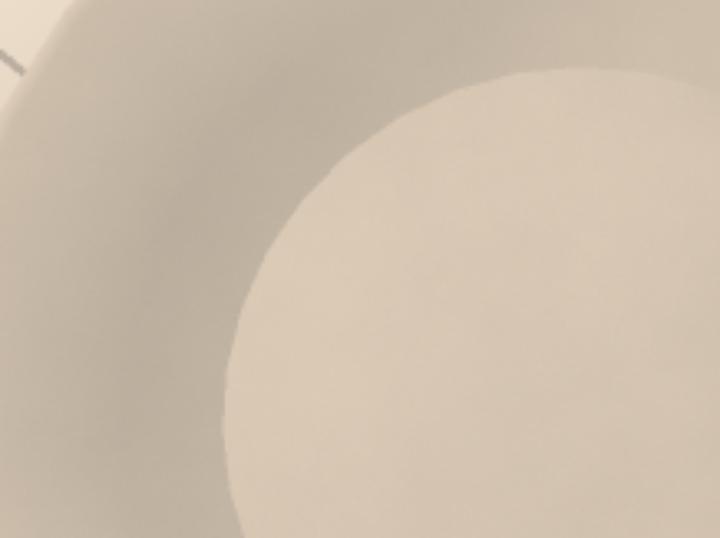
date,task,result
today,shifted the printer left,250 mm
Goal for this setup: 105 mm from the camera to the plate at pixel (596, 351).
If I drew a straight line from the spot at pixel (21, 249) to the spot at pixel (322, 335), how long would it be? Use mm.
62 mm
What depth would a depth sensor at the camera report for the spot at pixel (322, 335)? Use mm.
216 mm
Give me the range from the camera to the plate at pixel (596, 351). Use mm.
217 mm
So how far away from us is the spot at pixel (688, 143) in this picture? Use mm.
214 mm
